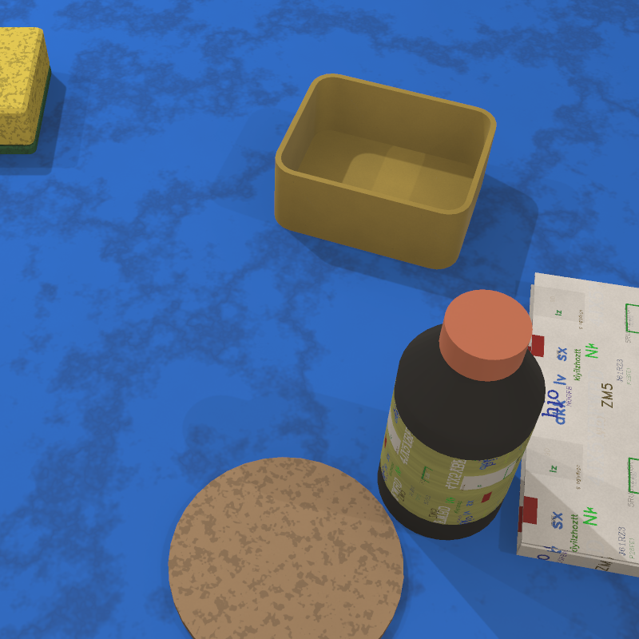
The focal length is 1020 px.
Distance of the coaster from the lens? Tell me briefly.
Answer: 416 mm from the camera.
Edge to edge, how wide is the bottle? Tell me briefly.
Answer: I'd say 52 mm.
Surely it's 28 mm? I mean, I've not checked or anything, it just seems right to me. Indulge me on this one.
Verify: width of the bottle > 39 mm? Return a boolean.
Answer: true
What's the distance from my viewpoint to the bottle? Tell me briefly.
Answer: About 358 mm from the camera.
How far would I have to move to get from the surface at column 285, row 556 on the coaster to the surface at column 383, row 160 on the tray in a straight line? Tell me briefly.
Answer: ~236 mm
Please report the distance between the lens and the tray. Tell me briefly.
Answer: Maybe 554 mm.
